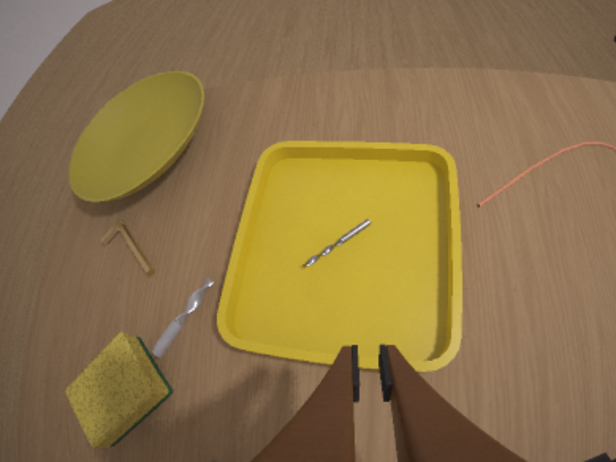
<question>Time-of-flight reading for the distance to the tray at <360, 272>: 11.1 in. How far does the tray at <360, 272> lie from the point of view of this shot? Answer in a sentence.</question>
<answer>You said it's 11.1 in.</answer>
